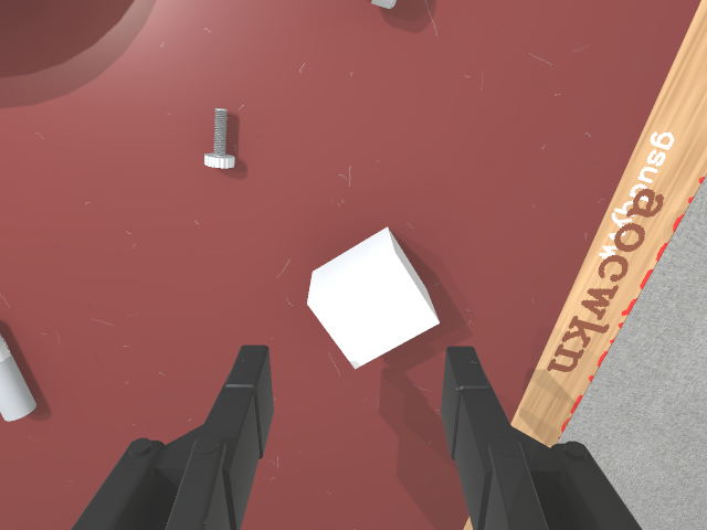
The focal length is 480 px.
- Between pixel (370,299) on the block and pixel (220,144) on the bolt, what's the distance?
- 8.8 cm.
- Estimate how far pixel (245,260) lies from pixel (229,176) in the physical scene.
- 3.9 cm.
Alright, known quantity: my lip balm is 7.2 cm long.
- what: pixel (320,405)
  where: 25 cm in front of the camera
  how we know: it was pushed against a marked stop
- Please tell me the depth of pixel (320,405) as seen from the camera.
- 25 cm.
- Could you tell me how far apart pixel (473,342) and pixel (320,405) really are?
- 8.4 cm.
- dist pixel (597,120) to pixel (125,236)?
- 21 cm.
